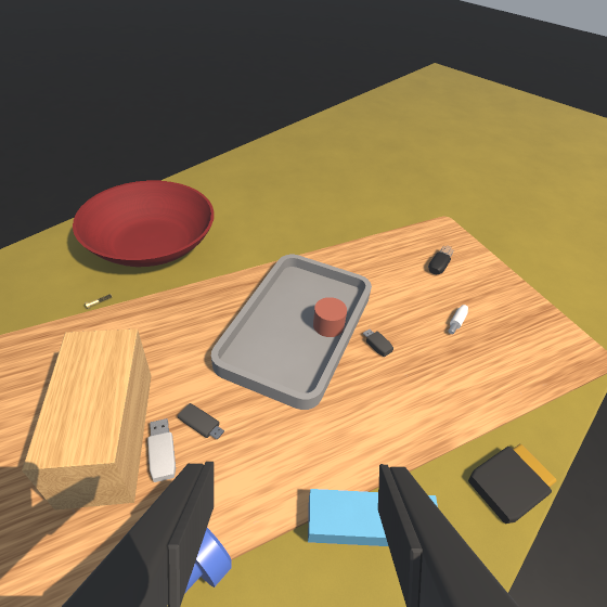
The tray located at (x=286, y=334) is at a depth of 15.6 in.
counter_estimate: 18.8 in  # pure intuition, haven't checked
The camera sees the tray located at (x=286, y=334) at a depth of 15.6 in.
